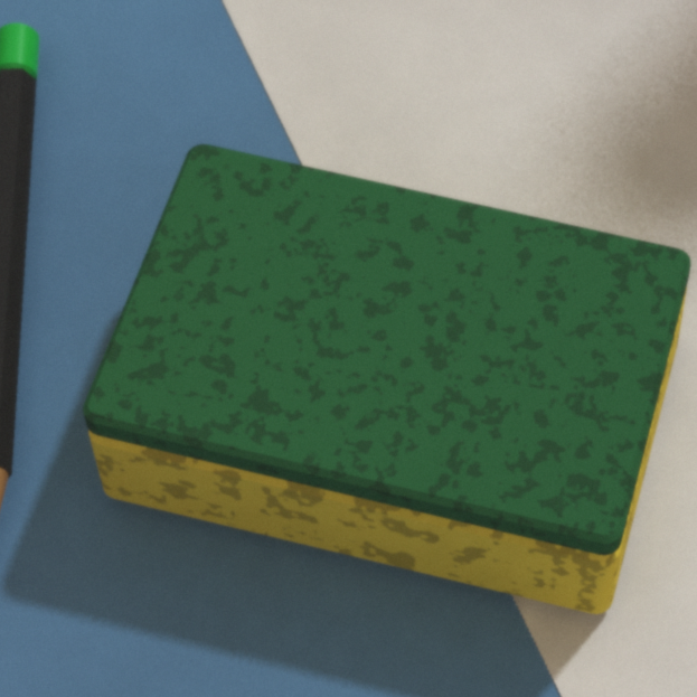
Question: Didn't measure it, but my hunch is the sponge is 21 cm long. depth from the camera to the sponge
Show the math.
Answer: Real span: about 8.9 cm
Edges: (123, 307), (654, 435)
Span in the image = sqrt((654 - 123)^2 + (435 - 307)^2) = 546 px
Focal length: about 2270 px
Distance = focal length * real span / span in the image = 2270 * 8.9 / 546 = 37.0 cm
